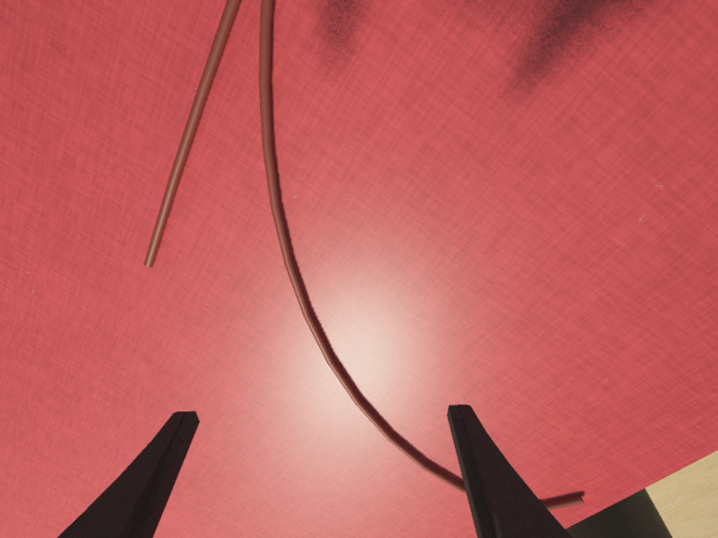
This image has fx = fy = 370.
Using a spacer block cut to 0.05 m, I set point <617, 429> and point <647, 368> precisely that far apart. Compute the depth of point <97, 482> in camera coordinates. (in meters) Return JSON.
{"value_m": 0.363}
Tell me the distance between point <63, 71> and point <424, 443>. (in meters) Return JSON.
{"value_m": 0.319}
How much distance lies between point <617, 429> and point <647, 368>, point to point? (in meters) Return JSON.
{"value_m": 0.05}
